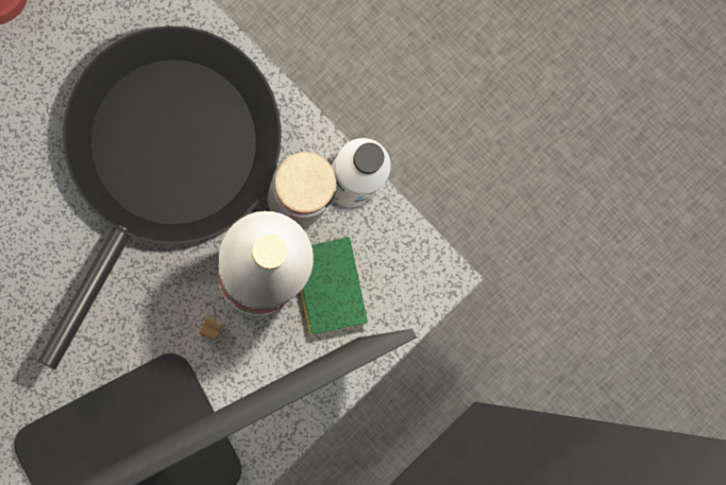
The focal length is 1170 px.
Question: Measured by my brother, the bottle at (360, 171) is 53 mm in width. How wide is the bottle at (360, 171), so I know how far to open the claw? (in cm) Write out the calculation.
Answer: True span = 5.3 cm (as stated)
No estimate is needed, so the answer is 5.3 cm.
